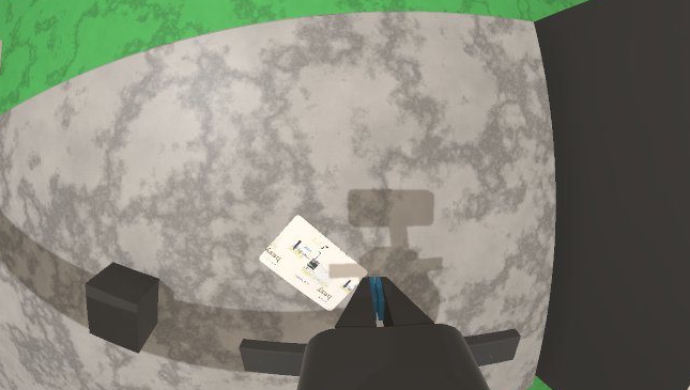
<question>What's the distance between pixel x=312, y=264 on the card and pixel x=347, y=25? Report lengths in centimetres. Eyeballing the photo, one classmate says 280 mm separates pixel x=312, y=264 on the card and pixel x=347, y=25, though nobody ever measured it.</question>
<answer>21.4</answer>
